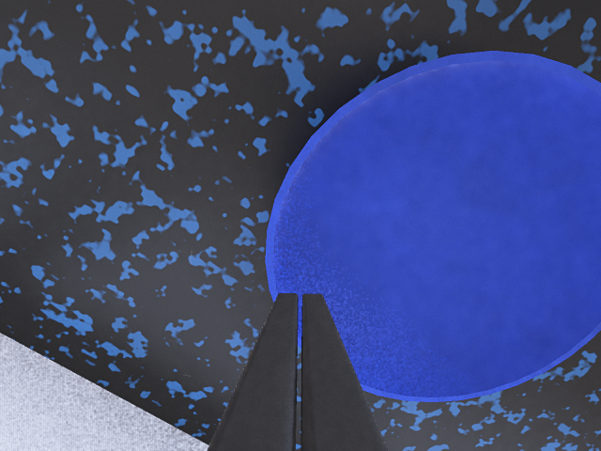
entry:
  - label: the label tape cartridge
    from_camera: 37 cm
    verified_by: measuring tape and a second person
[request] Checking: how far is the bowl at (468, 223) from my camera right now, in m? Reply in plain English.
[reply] In camera coordinates, the bowl at (468, 223) has a depth of 0.2 meters.
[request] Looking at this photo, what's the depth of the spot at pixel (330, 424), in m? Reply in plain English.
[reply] Relative to the camera, the spot at pixel (330, 424) sits at a depth of 0.062 meters.
